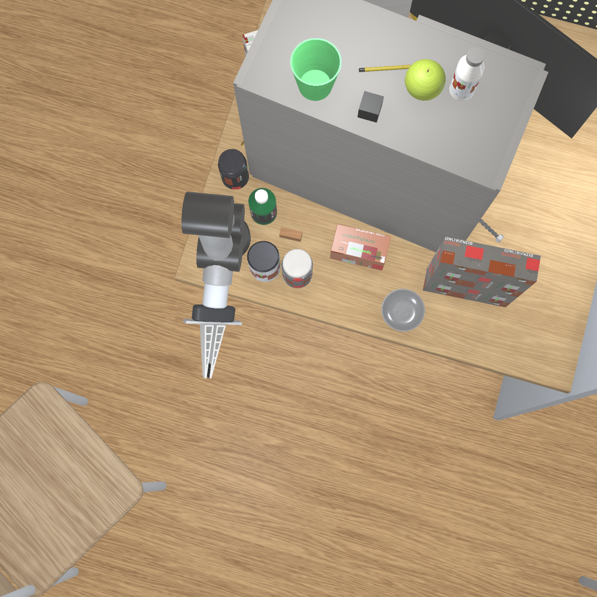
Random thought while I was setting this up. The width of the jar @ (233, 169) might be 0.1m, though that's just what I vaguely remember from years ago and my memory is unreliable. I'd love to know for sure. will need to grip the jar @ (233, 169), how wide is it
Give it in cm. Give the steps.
Depth: about 206.2 cm
Edge pixels: (219, 172), (247, 166)
Size in the image = sqrt((247 - 219)^2 + (172 - 166)^2) = 29 px
Focal length: about 890 px
Actual size = depth * size in the image / focal length = 206.2 * 29 / 890 = 6.7 cm
